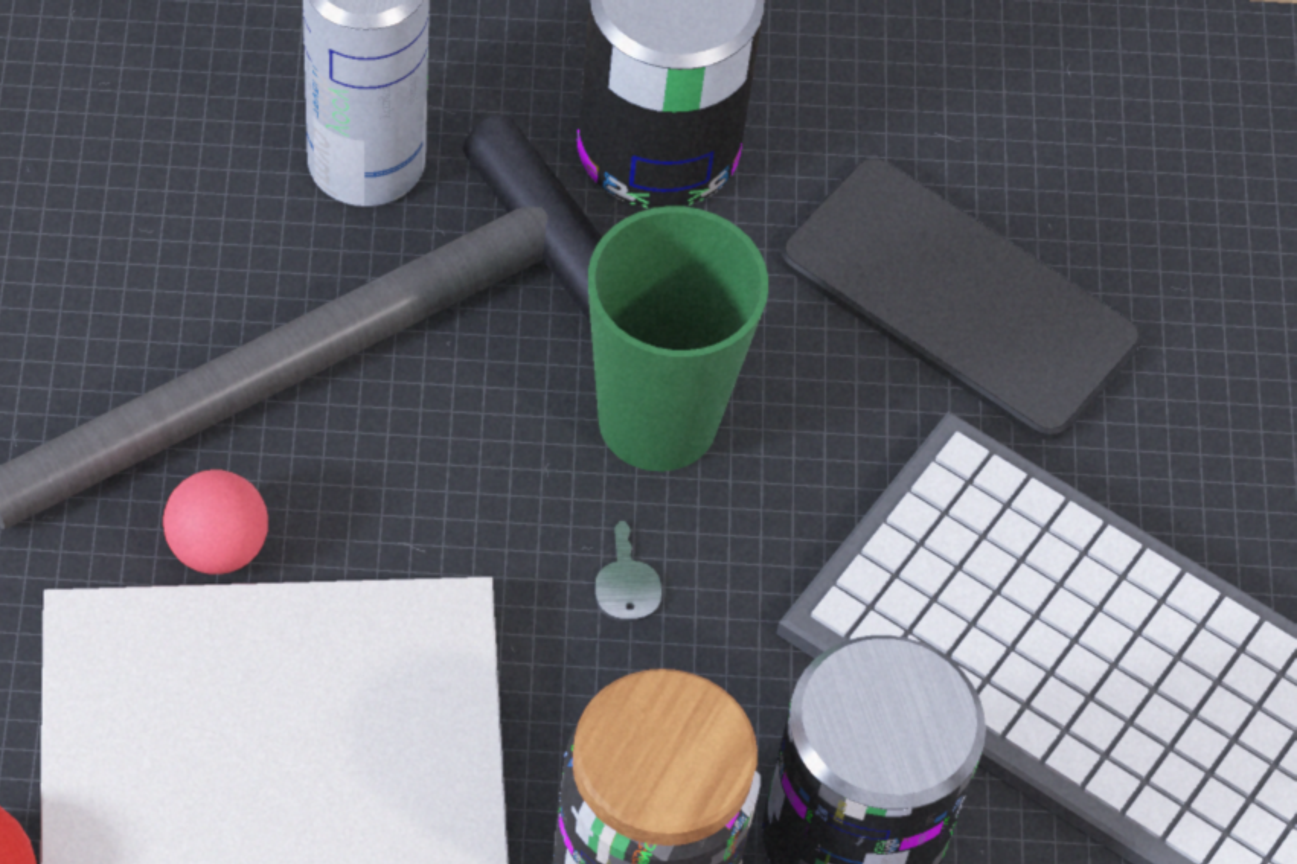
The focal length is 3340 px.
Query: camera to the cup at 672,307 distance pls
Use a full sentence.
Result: Seen from the camera, the cup at 672,307 lies at a depth of 142 centimetres.
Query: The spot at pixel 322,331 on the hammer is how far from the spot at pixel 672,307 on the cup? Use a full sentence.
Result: The distance from the spot at pixel 672,307 on the cup to the spot at pixel 322,331 on the hammer is 15 centimetres.
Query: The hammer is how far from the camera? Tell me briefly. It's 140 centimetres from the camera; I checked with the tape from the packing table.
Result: The camera is separated from the hammer by 140 centimetres.
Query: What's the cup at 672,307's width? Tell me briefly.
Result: The cup at 672,307 measures 6 centimetres across.
